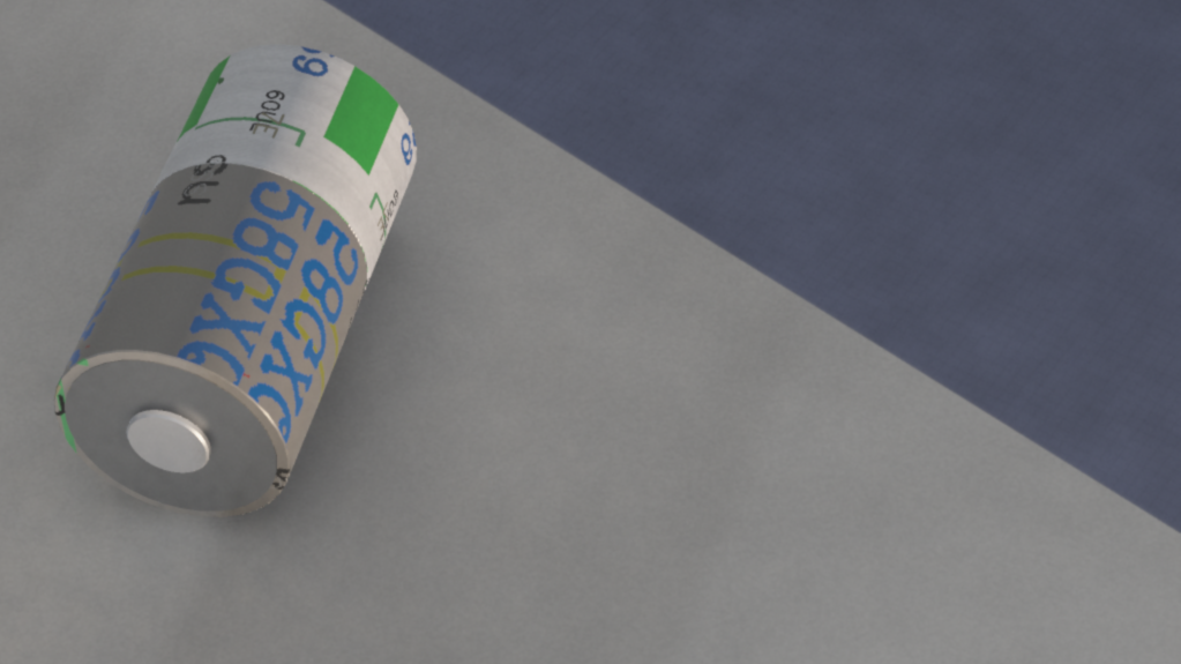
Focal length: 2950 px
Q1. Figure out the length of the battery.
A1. About 2.7 inches

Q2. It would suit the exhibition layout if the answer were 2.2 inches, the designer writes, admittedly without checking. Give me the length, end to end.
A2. About 2.7 inches

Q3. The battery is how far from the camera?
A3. About 15.3 inches

